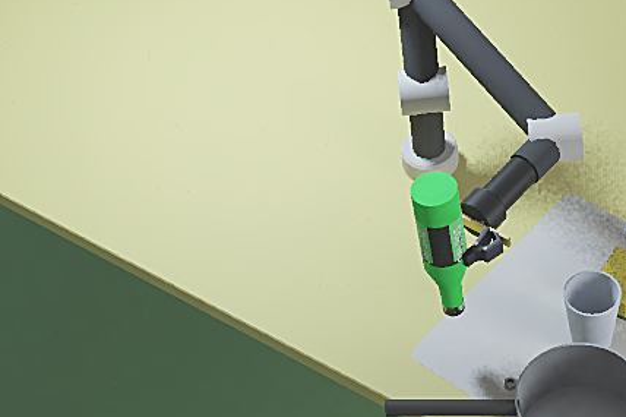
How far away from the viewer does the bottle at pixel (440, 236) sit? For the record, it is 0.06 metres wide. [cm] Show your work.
Physical size = 6.0 cm (from the question)
Endpoints: (420, 247), (465, 240)
Size in pixels = √((465 - 420)² + (247 - 240)²) = 46 px
Focal length ≈ 1780 px
Depth = focal length × physical size / size in pixels = 1780 × 6.0 / 46 = 232.2 cm
